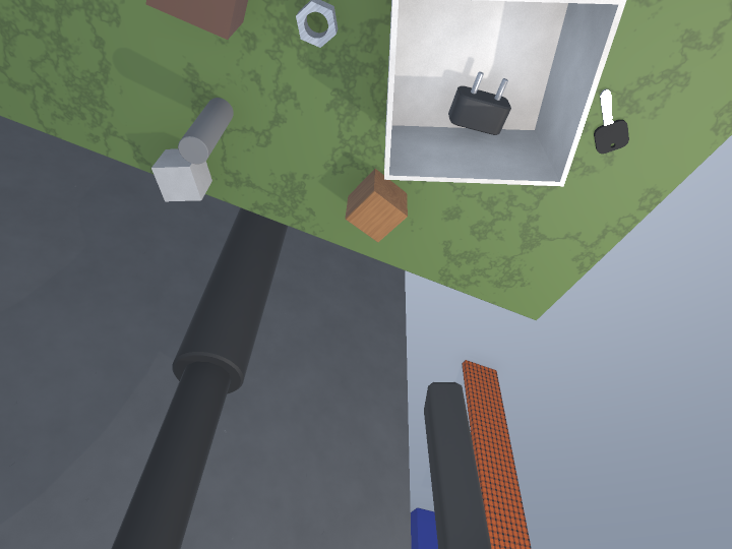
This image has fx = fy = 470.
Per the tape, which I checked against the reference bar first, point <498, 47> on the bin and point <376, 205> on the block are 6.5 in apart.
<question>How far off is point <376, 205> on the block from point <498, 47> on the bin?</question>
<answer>6.5 in.</answer>
